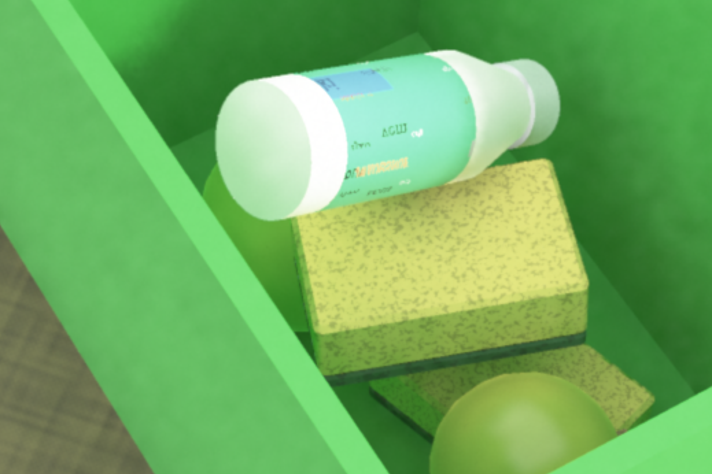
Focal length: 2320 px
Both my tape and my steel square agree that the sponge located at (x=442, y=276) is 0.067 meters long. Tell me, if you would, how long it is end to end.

0.067 meters.

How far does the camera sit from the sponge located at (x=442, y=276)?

0.556 meters.

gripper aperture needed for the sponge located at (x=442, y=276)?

0.044 meters.

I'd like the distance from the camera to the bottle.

0.528 meters.

